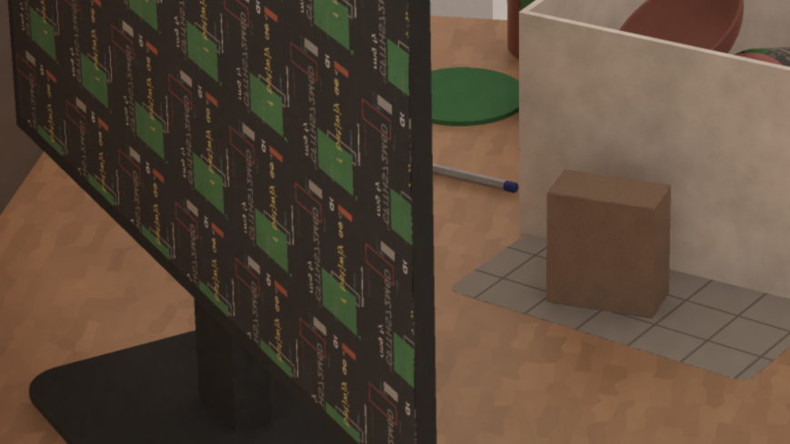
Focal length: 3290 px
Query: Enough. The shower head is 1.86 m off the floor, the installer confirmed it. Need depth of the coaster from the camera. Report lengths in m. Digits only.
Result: 2.53
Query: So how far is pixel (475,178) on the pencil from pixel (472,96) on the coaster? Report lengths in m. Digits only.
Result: 0.15
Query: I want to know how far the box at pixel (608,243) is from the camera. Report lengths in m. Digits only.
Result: 2.2
